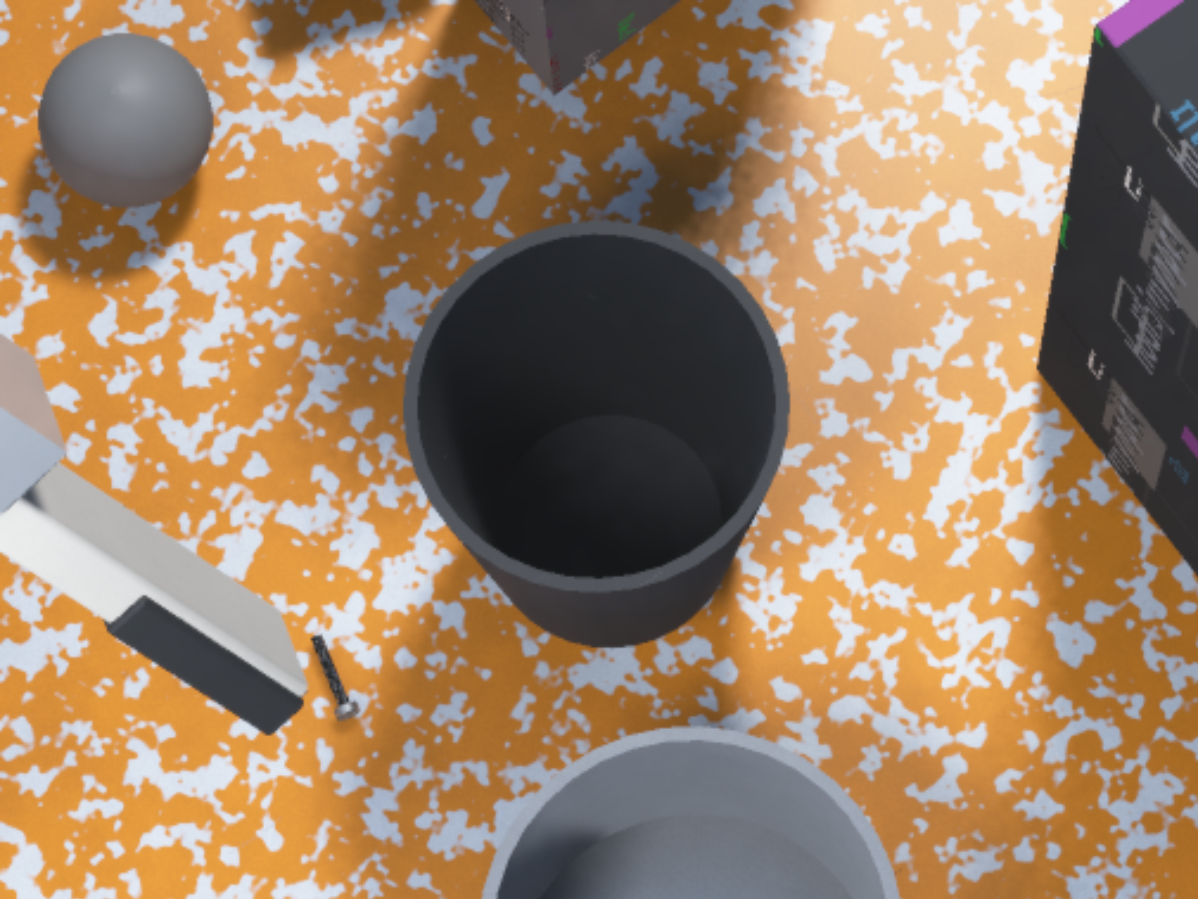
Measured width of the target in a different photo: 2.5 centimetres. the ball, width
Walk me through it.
Depth: about 118.9 cm
Edge pixels: (47, 81), (202, 158)
Apparent size = sqrt((202 - 47)^2 + (158 - 81)^2) = 173 px
Focal length: about 5230 px
Actual size = depth * apparent size / focal length = 118.9 * 173 / 5230 = 3.9 cm
